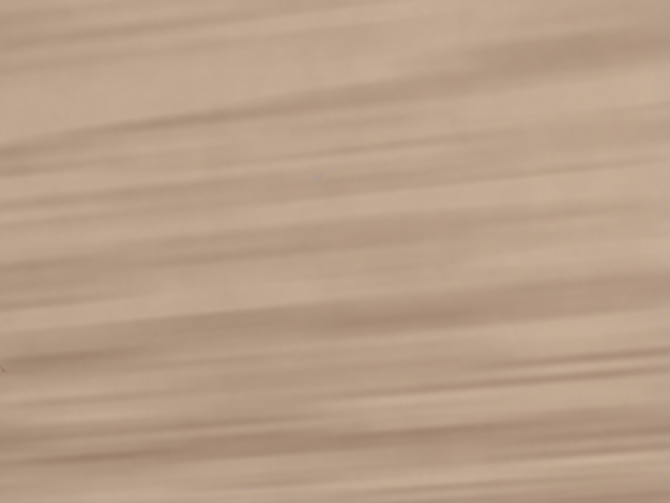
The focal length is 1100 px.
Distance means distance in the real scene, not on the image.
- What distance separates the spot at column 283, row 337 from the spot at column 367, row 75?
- Roughly 3.9cm
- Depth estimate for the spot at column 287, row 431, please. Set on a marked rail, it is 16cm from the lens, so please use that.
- 16cm
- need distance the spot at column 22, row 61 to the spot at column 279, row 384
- Roughly 5.4cm
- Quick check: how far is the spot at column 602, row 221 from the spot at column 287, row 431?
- Roughly 5.6cm
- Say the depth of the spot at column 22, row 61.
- Roughly 13.8cm
